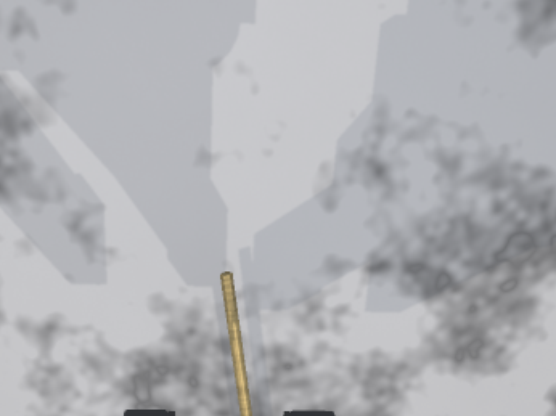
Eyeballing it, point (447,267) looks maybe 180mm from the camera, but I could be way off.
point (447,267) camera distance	175mm.
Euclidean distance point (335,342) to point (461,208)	49mm.
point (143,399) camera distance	173mm.
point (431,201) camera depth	169mm.
